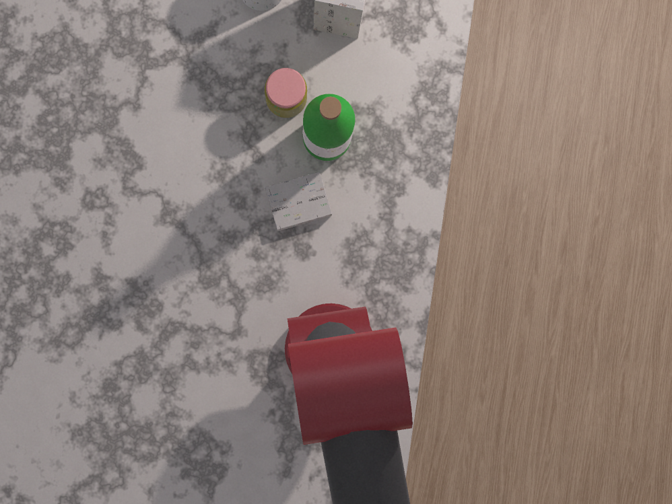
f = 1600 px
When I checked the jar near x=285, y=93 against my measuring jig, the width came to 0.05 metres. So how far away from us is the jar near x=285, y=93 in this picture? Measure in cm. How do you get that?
Real span ≈ 5.0 cm (as stated)
Opposite edges: (264, 92), (306, 92)
Span in pixels = 306 - 264 = 42 px
Depth = focal length · real span / span in pixels = 1600 · 5.0 / 42 = 190.5 cm
